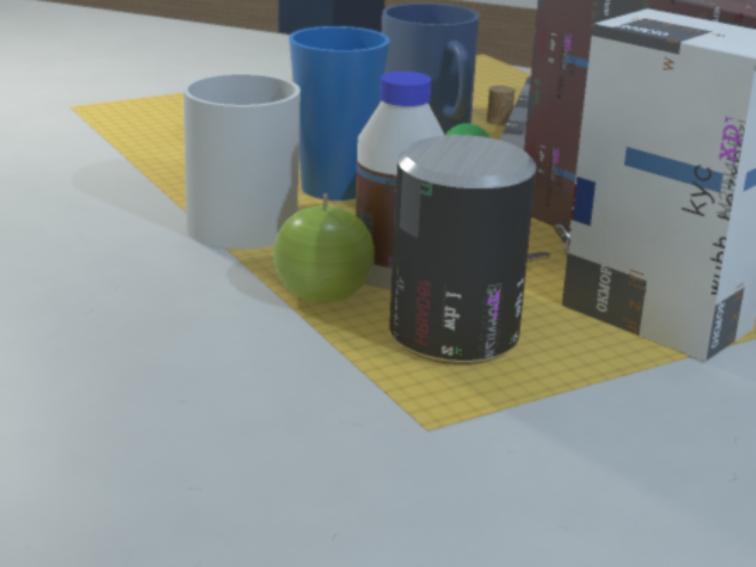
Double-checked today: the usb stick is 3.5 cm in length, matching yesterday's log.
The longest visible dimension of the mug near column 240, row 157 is 12.3 cm.
